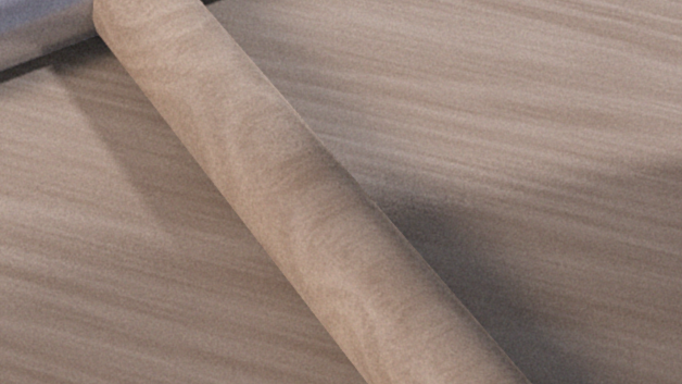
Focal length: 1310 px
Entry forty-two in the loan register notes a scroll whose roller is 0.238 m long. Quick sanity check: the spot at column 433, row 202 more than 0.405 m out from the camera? No
